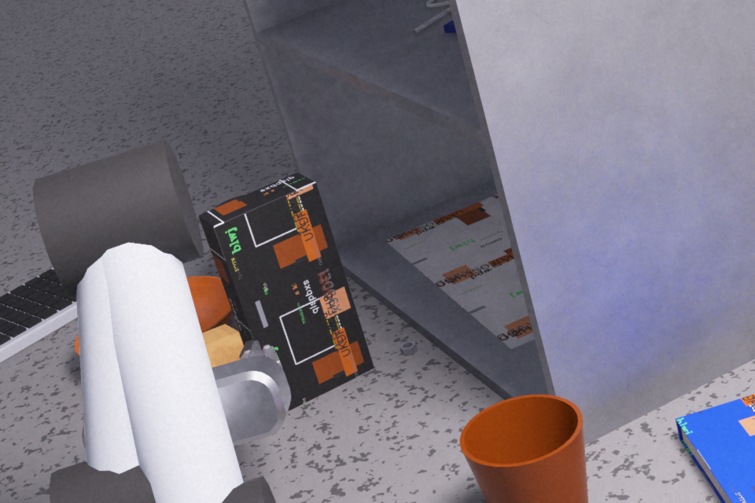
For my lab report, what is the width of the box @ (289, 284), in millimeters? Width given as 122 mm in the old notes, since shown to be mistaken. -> 96 mm.
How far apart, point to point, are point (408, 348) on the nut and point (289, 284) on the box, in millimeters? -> 126 mm.
